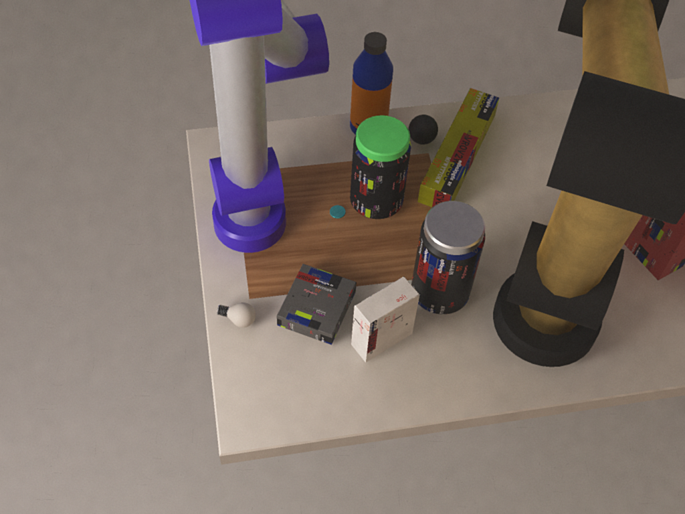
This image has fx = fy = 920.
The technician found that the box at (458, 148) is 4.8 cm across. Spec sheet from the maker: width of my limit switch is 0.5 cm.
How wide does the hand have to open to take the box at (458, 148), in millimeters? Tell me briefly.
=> 48 millimeters, going by the figure you gave.
